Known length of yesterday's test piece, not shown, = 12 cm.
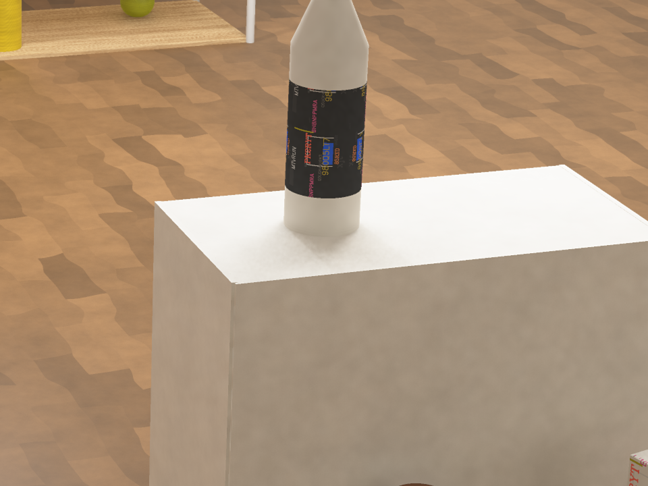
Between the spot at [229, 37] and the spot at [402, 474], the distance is 200 cm.
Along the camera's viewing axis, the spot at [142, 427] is 268 cm out.
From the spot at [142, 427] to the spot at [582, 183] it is 58 cm.
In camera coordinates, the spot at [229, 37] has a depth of 421 cm.
